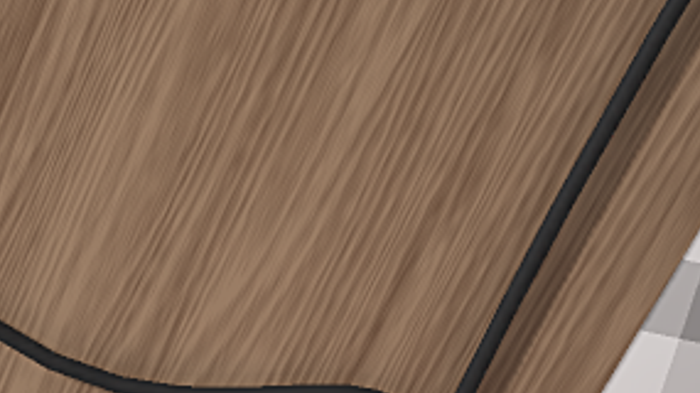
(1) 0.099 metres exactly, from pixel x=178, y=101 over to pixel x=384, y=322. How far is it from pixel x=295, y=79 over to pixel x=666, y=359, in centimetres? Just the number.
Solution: 15.3
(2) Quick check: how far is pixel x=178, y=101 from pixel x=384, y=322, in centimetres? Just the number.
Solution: 9.9
